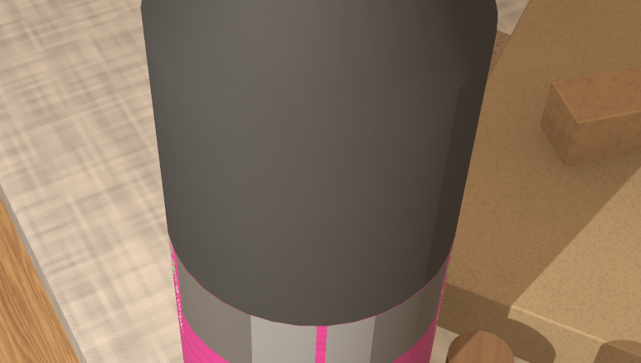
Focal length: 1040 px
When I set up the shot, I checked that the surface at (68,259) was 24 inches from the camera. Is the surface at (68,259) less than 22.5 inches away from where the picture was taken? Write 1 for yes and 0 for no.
0
